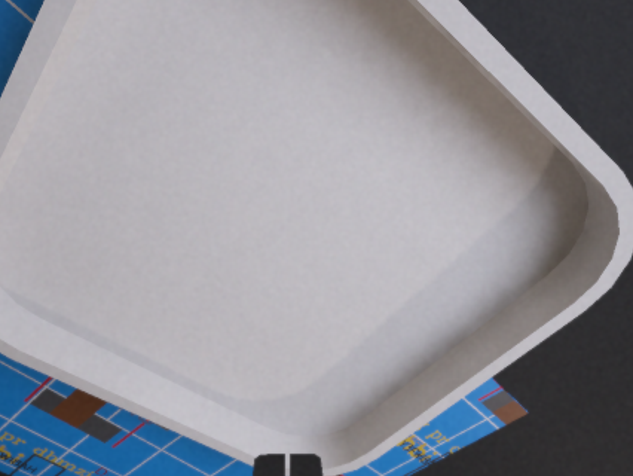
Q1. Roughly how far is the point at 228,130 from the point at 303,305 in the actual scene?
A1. About 8.7 centimetres.

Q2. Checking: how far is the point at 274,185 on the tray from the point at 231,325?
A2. About 7.4 centimetres.

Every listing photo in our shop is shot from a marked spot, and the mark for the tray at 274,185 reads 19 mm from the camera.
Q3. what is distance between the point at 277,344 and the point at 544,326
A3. About 11.8 centimetres.

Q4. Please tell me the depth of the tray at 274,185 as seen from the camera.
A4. Roughly 18.8 centimetres. The 19 mm figure must have the wrong number or unit.

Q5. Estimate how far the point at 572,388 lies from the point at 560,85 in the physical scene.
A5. About 16.8 centimetres.

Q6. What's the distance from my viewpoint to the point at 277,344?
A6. About 23 centimetres.

